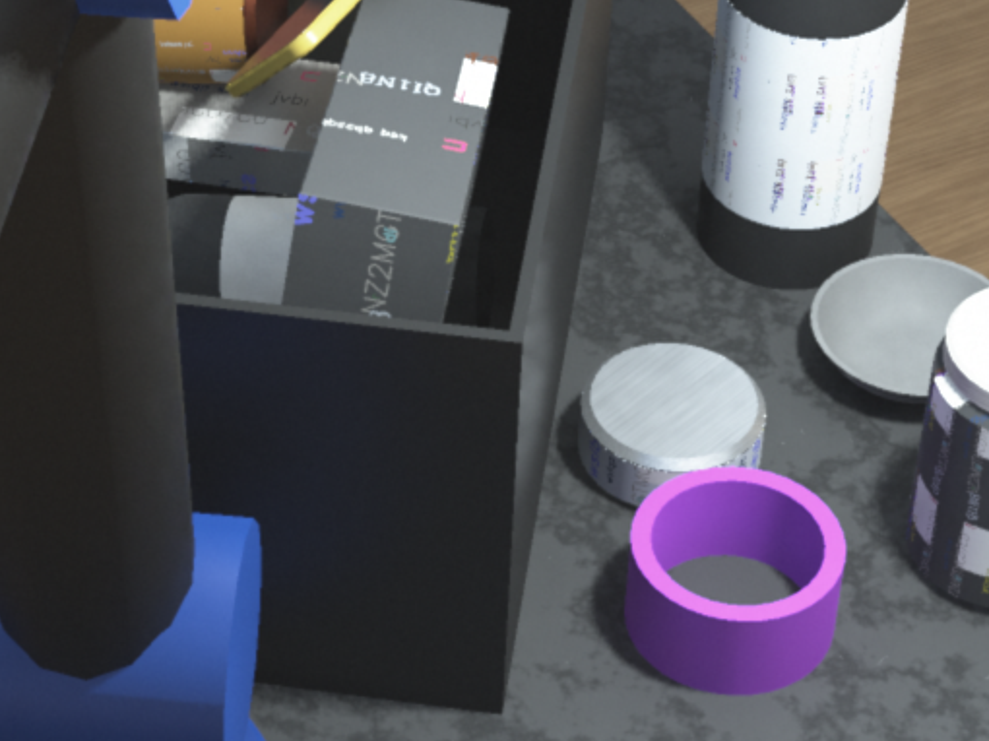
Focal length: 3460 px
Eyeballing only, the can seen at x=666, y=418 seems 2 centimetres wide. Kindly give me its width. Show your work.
Distance from the camera ≈ 159.2 cm
Edge pixels: (578, 446), (757, 387)
Span in pixels = sqrt((757 - 578)^2 + (446 - 387)^2) = 188 px
Real span = distance from the camera * span in pixels / focal length = 159.2 * 188 / 3460 = 8.7 cm
